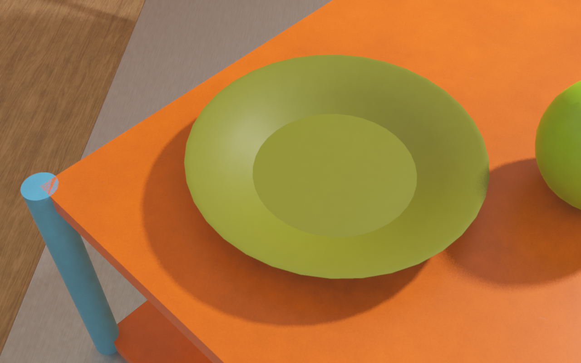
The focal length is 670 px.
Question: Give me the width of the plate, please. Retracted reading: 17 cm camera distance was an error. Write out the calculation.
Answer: Depth ≈ 34.3 cm
Edge pixels: (184, 166), (488, 166)
Apparent size = 488 - 184 = 304 px
Actual size = depth * apparent size / focal length = 34.3 * 304 / 670 = 15.6 cm
